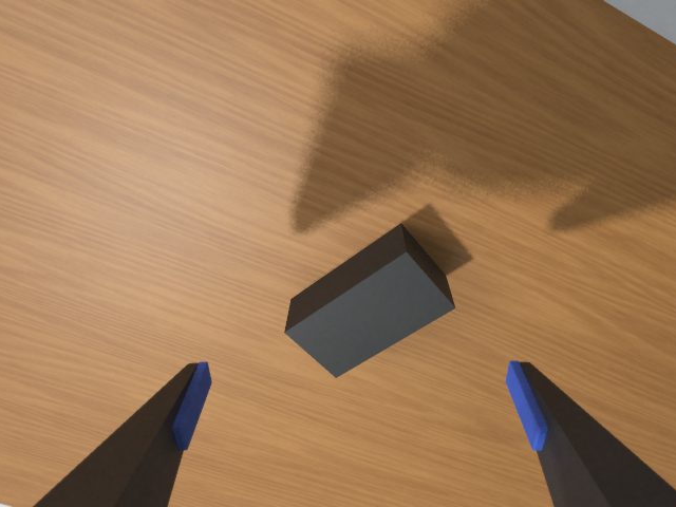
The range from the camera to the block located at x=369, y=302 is 155 millimeters.
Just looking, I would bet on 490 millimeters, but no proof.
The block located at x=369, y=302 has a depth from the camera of 155 millimeters.
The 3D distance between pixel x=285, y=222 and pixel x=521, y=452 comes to 159 millimeters.
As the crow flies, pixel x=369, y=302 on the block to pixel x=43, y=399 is 161 millimeters.
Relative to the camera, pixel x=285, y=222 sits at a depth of 163 millimeters.
